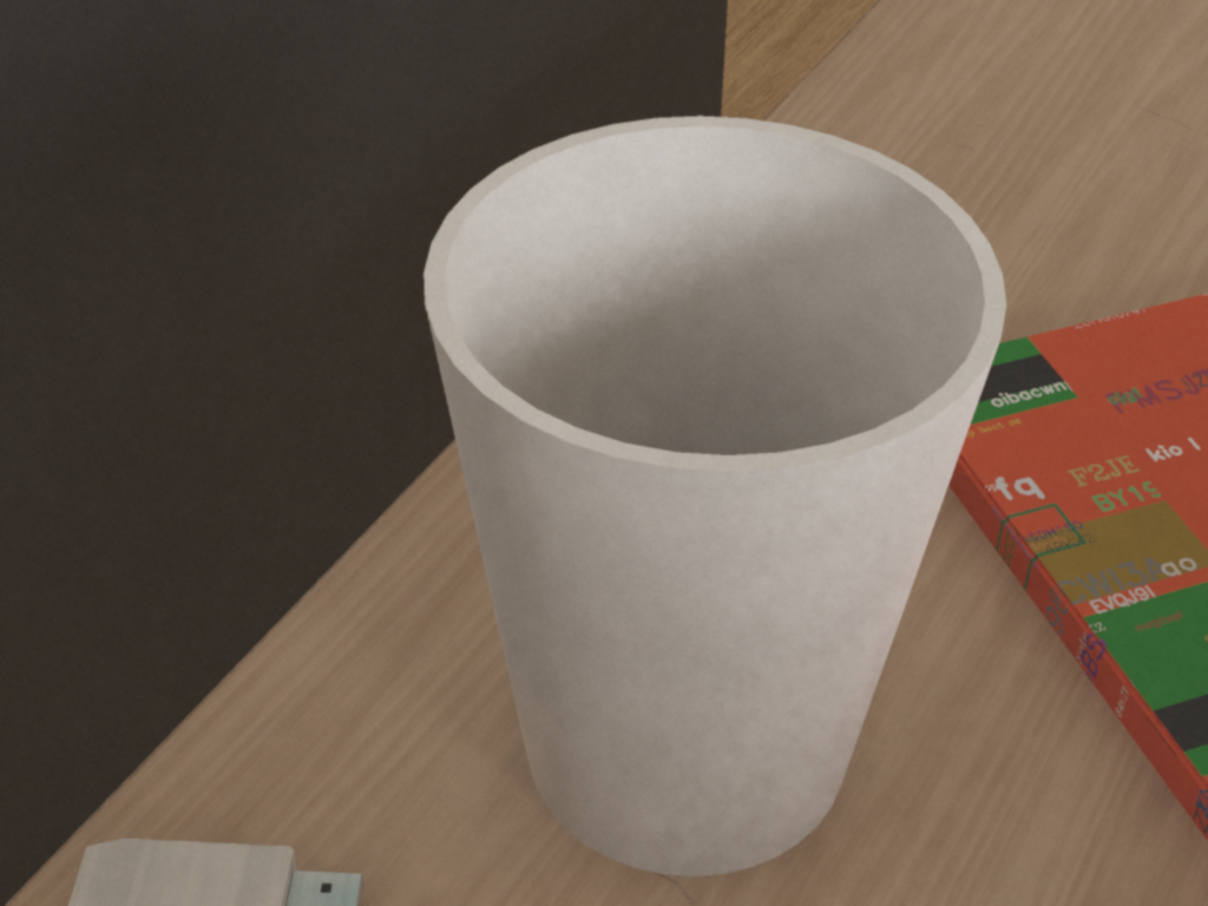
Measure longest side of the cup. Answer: approx. 12.2 cm
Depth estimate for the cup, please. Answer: approx. 25.3 cm
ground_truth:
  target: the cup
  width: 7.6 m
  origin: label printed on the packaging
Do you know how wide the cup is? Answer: That 7.6 m doesn't fit this picture. I'd estimate 7.6 cm.
